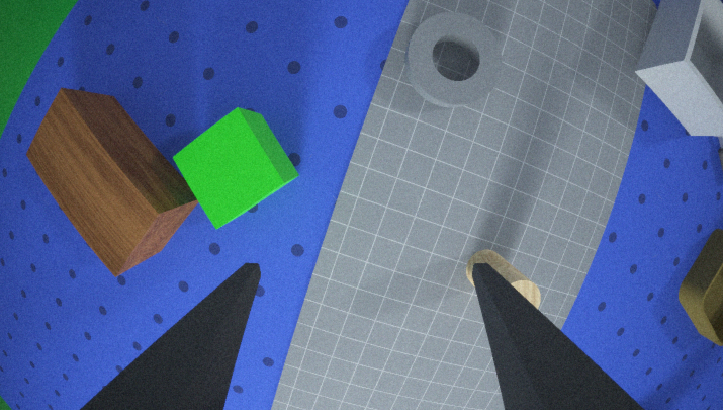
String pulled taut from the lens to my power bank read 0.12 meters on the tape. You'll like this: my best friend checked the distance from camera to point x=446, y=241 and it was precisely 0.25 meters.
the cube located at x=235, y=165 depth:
0.194 meters
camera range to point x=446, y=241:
0.25 meters
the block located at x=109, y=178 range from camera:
0.183 meters
